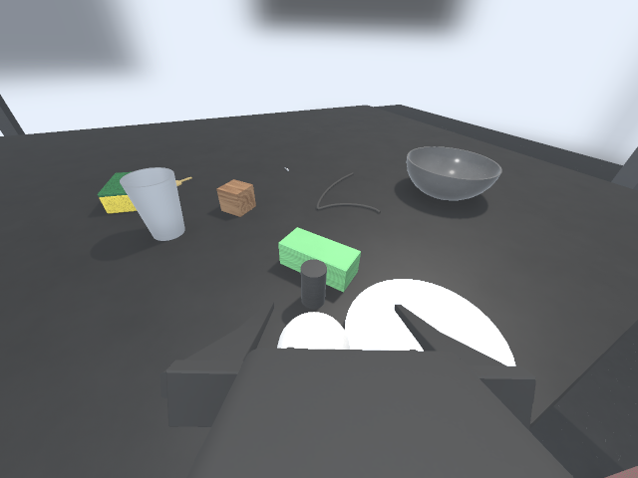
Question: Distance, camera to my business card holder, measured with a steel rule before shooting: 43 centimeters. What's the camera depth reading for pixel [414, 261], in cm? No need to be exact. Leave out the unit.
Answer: 40

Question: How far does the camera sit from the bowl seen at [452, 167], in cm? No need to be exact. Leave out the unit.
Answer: 61

